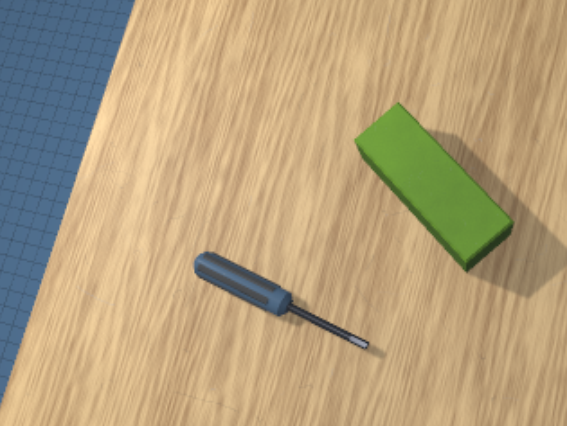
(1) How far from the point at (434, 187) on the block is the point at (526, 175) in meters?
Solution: 0.061 m
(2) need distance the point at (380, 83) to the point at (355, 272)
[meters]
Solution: 0.114 m
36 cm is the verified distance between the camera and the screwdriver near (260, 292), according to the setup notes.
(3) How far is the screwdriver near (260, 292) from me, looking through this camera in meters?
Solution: 0.36 m
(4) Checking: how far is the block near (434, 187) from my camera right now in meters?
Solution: 0.33 m
